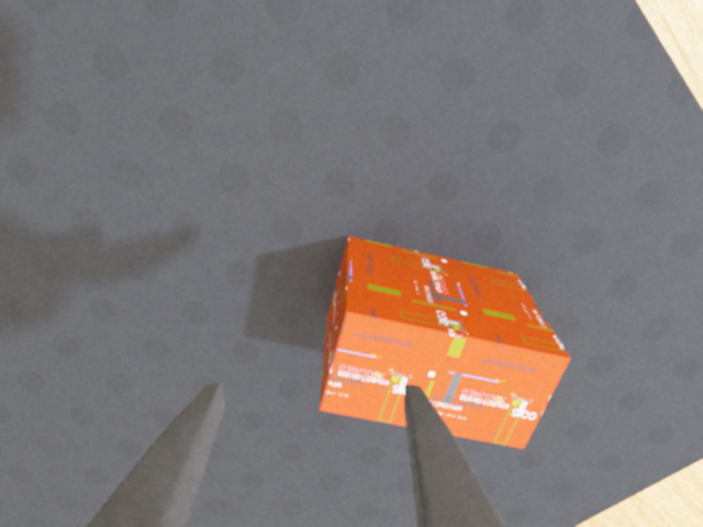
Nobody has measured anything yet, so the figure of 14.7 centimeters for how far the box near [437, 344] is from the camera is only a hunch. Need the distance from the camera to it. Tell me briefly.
20.2 centimeters or so.

